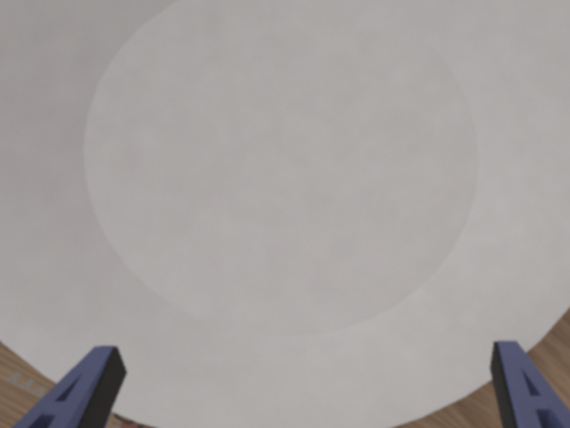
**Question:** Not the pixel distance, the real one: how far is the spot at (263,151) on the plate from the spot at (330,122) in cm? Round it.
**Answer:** 2

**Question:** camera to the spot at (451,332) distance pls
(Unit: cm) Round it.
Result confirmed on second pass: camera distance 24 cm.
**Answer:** 24

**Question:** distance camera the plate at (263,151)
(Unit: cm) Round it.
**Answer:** 21

